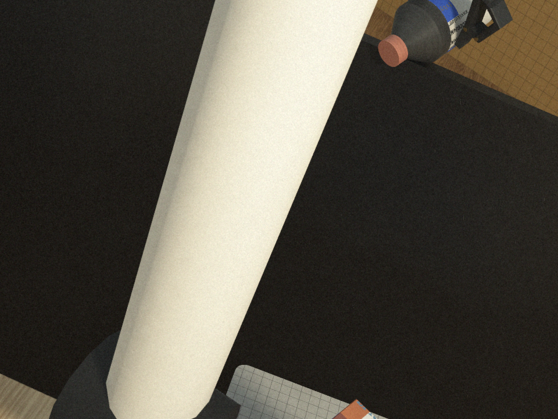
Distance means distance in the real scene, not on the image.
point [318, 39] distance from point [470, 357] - 72 cm
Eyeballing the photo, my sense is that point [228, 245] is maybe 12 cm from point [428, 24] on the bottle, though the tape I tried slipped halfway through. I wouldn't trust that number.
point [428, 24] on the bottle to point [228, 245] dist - 41 cm
